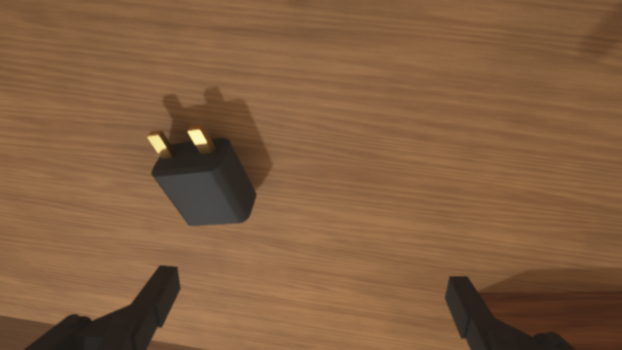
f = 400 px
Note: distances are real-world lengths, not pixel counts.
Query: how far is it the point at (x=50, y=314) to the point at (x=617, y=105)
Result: 491 millimeters.
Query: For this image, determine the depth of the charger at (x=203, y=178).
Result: 187 millimeters.
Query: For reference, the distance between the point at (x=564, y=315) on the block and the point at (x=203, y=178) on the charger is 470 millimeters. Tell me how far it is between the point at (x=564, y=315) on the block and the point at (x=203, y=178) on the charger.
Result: 470 millimeters.
